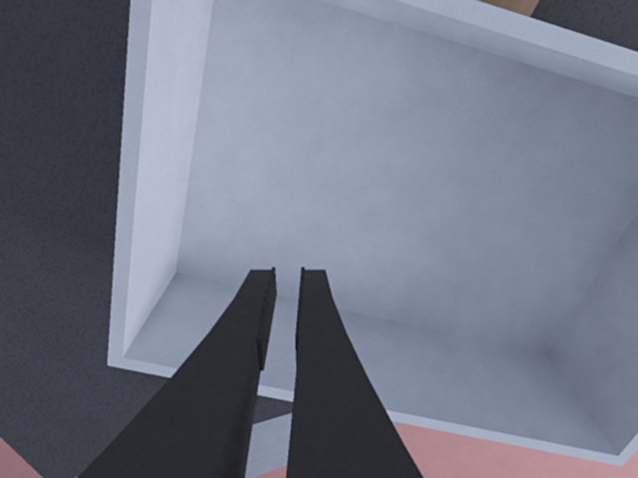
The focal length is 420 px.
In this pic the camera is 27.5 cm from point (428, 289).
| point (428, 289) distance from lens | 27.5 cm |
